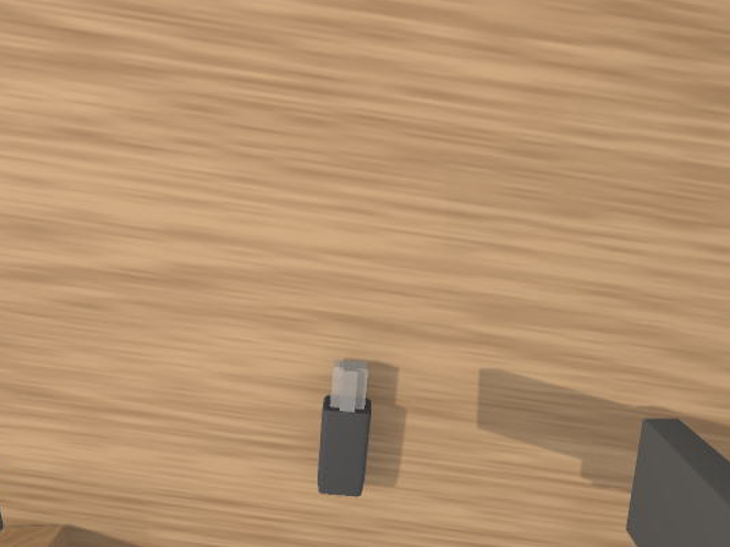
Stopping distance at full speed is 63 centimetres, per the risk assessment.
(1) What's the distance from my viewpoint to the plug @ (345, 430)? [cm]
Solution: Around 18 cm
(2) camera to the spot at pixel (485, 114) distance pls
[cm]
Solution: Around 16.5 cm
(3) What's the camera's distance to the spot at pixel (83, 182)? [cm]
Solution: Around 17.1 cm
